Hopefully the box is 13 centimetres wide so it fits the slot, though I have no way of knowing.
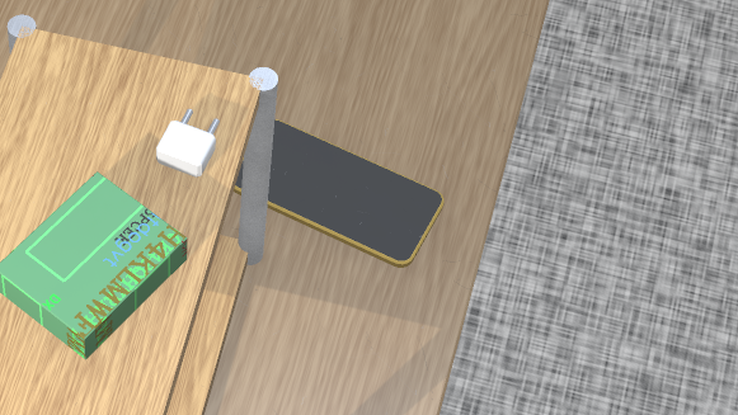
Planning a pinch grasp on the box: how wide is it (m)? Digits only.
0.1
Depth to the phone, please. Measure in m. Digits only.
1.56
